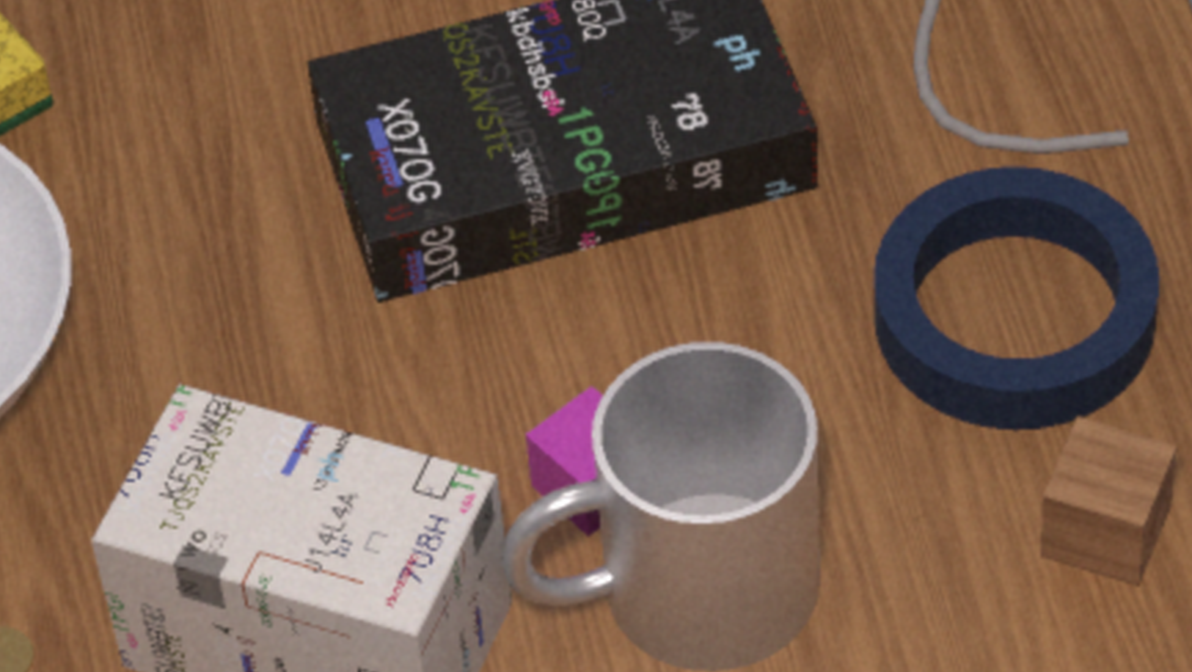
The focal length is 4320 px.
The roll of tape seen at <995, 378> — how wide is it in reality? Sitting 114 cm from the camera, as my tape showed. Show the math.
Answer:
Depth ≈ 114.0 cm (given)
Endpoints: (874, 297), (1157, 297)
Apparent size = 1157 - 874 = 283 px
Real size = depth × apparent size / focal length = 114.0 × 283 / 4320 = 7.5 cm
